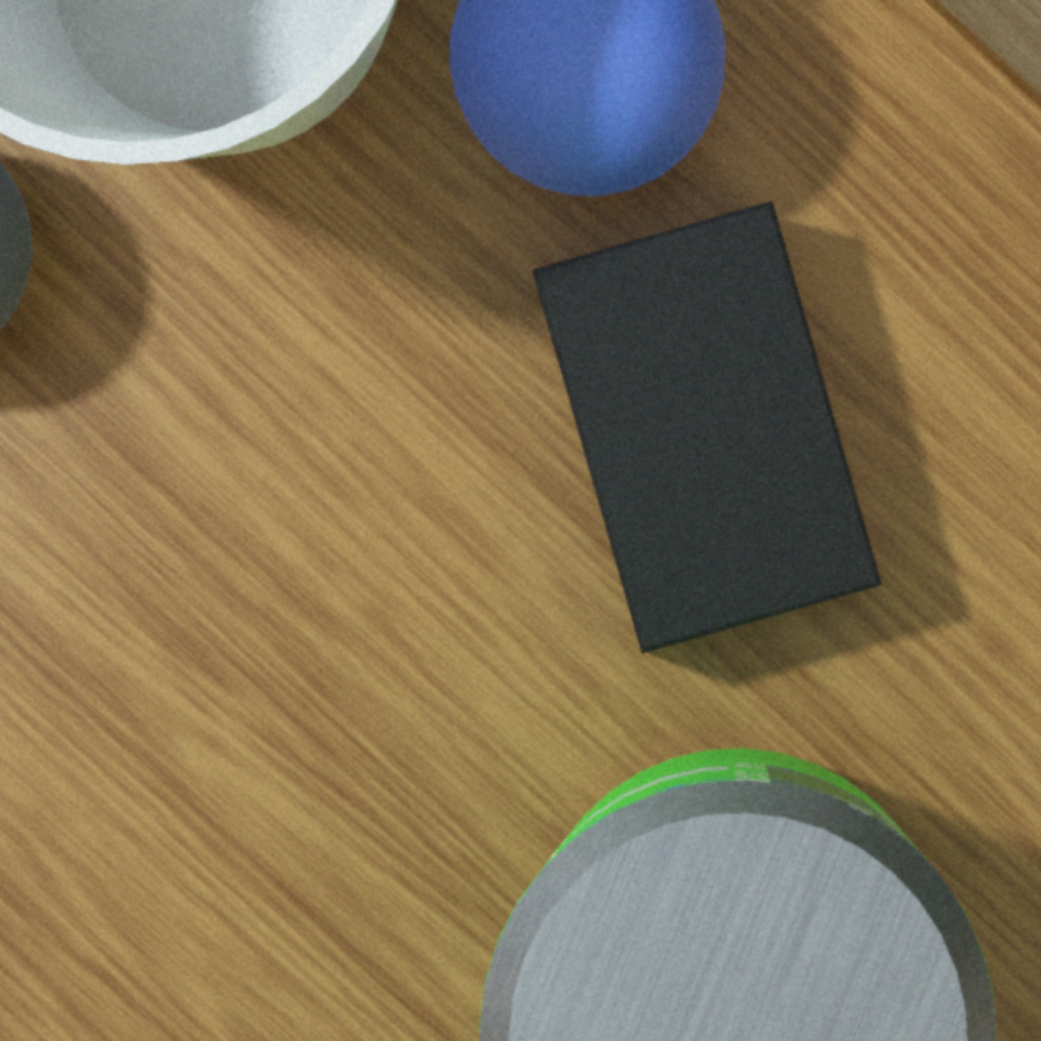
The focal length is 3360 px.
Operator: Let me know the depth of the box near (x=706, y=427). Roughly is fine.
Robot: 52 cm
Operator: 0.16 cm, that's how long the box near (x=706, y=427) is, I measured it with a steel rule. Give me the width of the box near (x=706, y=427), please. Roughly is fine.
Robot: 4 cm
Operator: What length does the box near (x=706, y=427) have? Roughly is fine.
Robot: About 6 cm, going by the photo. Is 0.16 cm a typo?
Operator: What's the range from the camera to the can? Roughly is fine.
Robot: 42 cm
